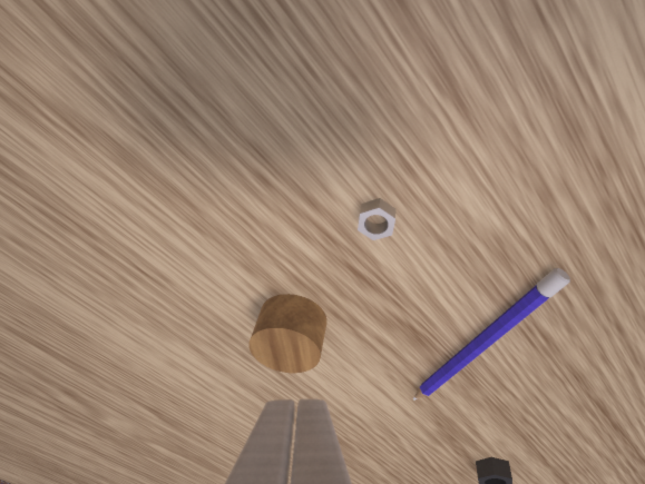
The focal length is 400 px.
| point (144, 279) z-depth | 24.3 cm |
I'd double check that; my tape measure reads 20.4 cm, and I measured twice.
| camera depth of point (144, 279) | 20.4 cm |
